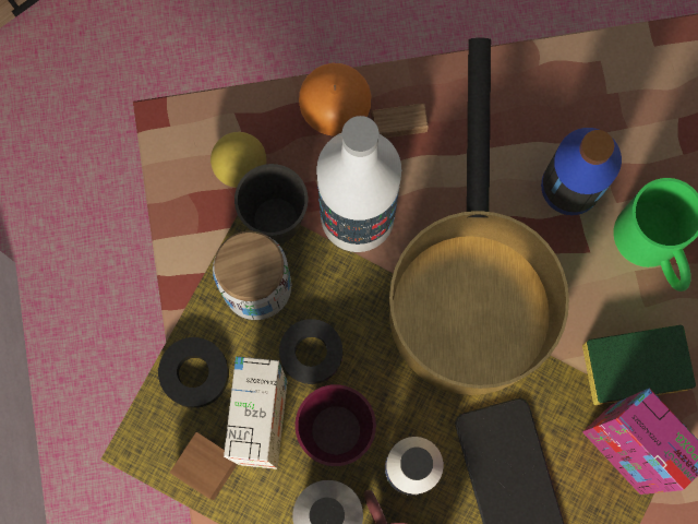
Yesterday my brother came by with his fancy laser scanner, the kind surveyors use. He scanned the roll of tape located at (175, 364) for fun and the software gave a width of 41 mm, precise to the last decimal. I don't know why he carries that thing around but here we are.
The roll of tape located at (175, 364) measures 41 mm across.
